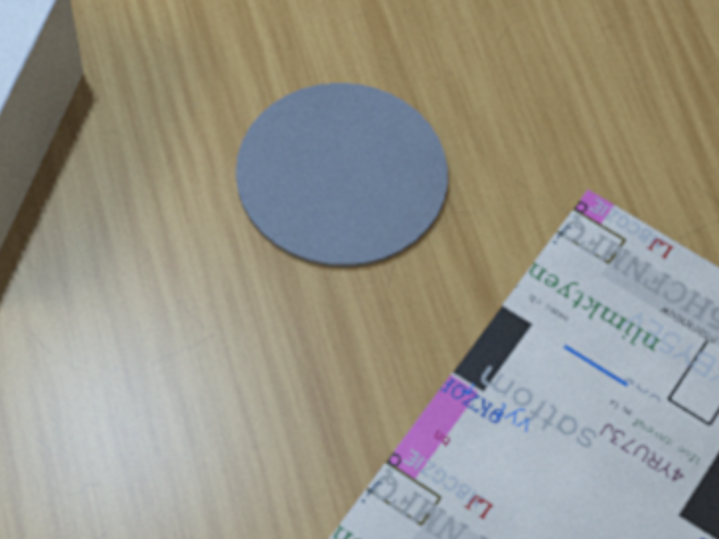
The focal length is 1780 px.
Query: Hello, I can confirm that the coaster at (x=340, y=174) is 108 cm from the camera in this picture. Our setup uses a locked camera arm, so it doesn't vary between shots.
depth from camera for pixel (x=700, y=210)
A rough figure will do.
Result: The camera is 108 cm from pixel (x=700, y=210).
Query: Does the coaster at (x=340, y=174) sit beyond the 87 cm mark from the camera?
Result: Yes
